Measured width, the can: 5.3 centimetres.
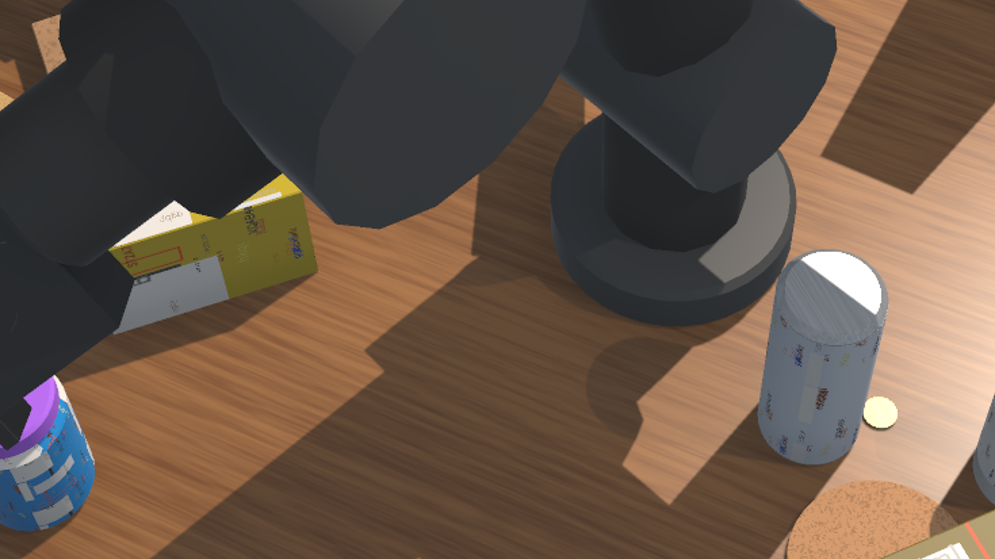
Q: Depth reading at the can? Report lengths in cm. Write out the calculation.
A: Real span ≈ 5.3 cm (from the question)
Edge pixels: (767, 348), (873, 365)
Apparent span = √((873 − 767)² + (365 − 348)²) = 107 px
Focal length ≈ 1950 px
Distance from the camera = focal length × real span ÷ apparent span = 1950 × 5.3 ÷ 107 = 96.6 cm
